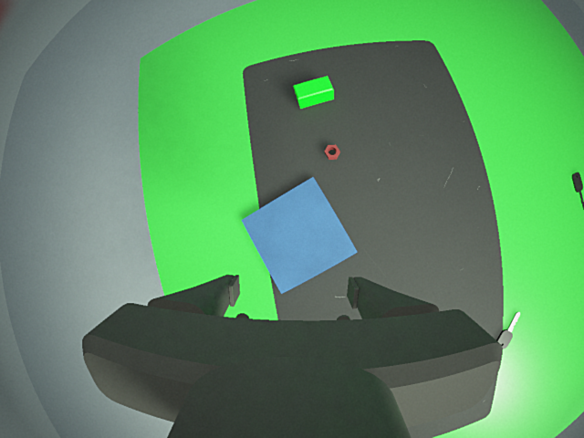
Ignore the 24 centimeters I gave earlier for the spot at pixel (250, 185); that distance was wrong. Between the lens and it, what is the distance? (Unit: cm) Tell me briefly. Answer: I'd say 25 centimeters.
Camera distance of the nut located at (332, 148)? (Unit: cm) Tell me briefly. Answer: Depth: 23 centimeters.
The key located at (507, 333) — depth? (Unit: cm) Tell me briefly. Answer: The key located at (507, 333) sits about 18 centimeters away.
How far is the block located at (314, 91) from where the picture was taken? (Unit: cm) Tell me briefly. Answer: Looks like 22 centimeters.
